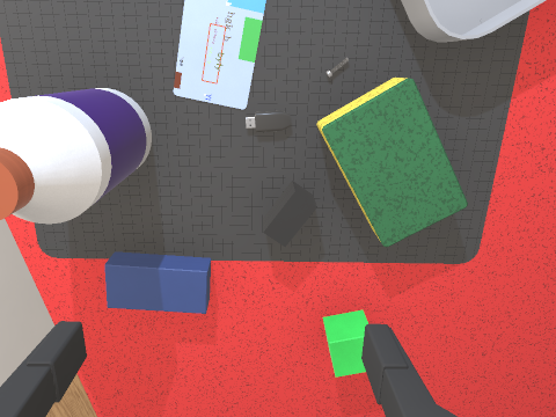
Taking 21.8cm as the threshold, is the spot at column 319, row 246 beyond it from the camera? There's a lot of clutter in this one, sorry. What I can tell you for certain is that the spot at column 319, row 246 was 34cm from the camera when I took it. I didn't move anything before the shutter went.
yes
